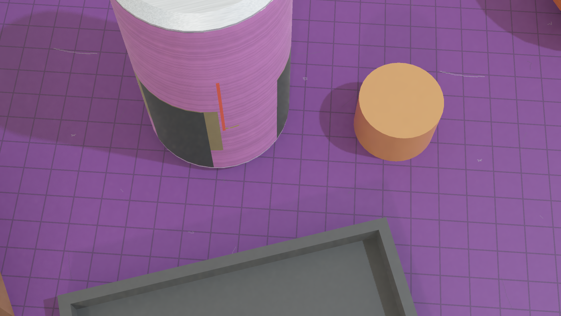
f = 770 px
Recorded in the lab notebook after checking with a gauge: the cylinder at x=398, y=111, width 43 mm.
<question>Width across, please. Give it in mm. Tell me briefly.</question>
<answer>From what you told me, 43 mm.</answer>
